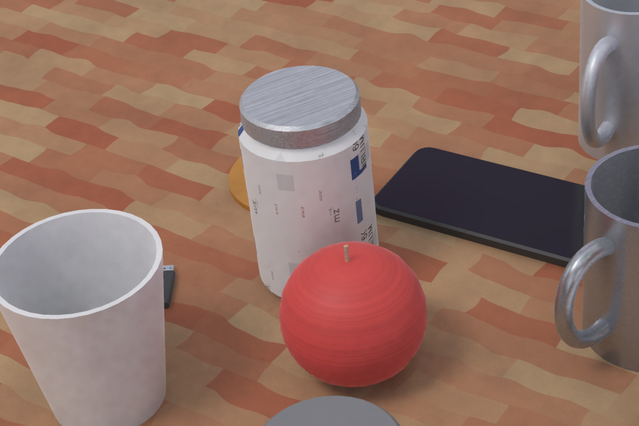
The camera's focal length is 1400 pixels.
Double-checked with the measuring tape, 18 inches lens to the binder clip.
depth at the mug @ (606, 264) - 28.9 inches
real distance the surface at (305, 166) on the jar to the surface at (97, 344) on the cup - 5.9 inches
